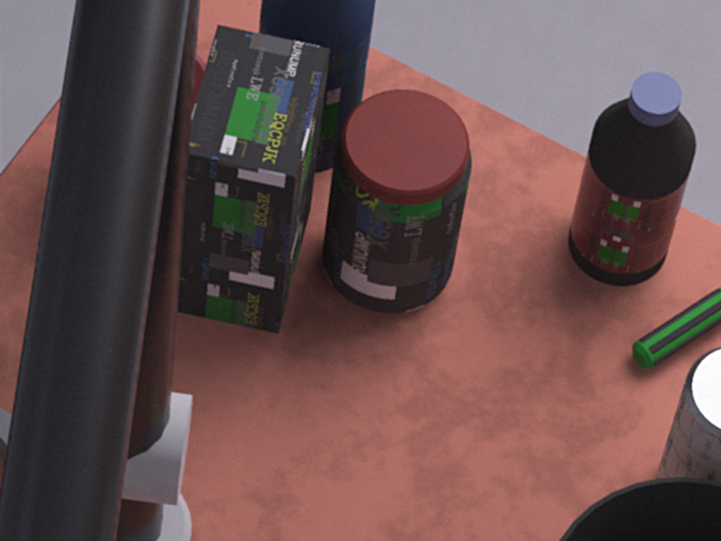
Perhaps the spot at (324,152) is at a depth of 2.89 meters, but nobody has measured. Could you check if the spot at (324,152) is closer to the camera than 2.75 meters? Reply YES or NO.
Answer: YES.
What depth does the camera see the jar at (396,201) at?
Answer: Approximately 2.07 meters.
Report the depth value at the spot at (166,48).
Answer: It's roughly 1.48 meters from the lens.
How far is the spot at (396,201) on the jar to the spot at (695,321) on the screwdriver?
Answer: Somewhere around 0.22 meters.
